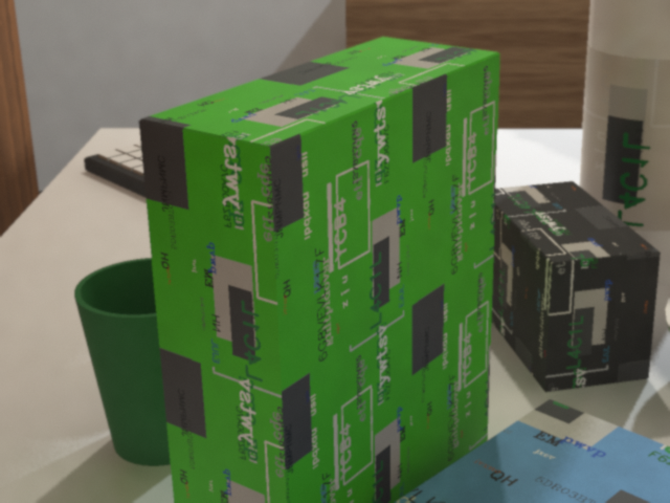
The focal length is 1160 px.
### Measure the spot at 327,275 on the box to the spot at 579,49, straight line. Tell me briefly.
Roughly 237.1cm in a straight line.

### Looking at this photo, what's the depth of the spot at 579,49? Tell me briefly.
Depth: 269.8cm.

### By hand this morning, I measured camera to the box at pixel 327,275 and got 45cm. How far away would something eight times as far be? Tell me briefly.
Going by the figure you gave, it's 360cm.

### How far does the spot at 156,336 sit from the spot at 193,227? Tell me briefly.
I get 13.4cm.

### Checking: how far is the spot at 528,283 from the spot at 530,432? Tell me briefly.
It comes to 13.2cm.

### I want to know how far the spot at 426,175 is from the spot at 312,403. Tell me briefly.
Straight line: 11cm.

